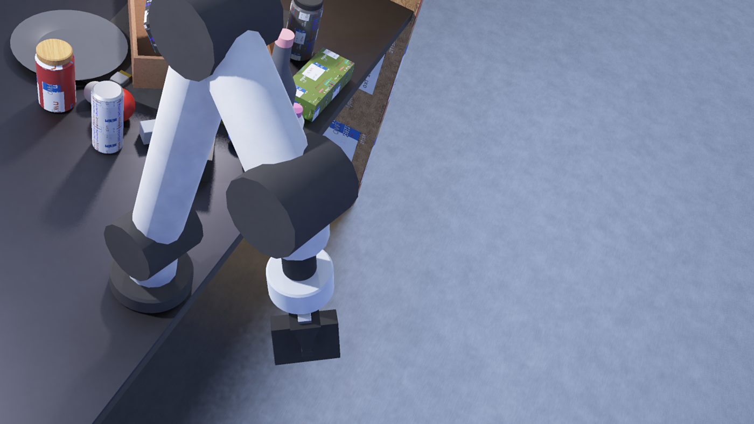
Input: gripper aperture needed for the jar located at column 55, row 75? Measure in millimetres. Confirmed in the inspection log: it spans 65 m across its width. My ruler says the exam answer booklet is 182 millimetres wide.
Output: It looks closer to 65 millimetres, so I'd double-check that 65 m.
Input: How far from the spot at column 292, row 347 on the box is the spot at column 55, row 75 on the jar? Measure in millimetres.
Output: Straight line: 706 millimetres.
